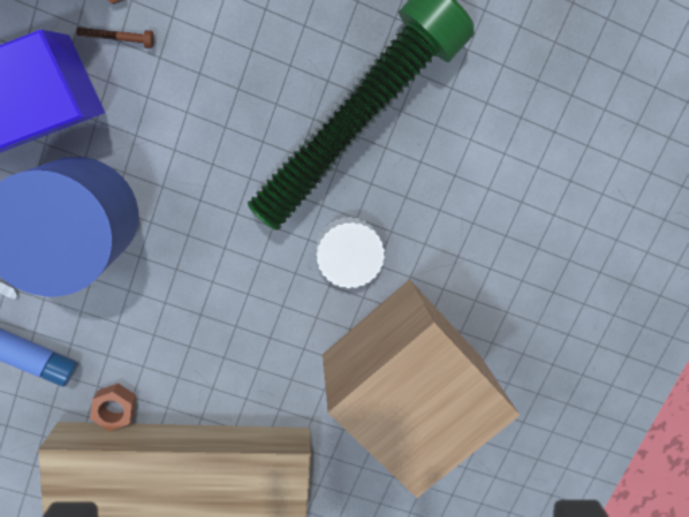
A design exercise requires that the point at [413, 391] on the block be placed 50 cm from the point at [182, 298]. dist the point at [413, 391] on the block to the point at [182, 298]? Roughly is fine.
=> roughly 12 cm
